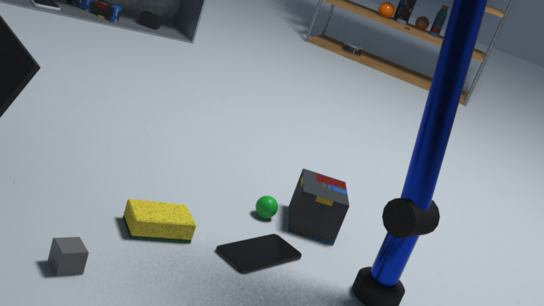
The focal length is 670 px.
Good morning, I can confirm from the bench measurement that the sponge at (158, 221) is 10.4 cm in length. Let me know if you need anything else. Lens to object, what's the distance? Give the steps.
True span = 10.4 cm, as given
Edge pixels: (122, 218), (196, 225)
Span in pixels = √((196 − 122)² + (225 − 218)²) = 74 px
Depth = focal length × true span ÷ span in pixels = 670 × 10.4 ÷ 74 = 94.2 cm
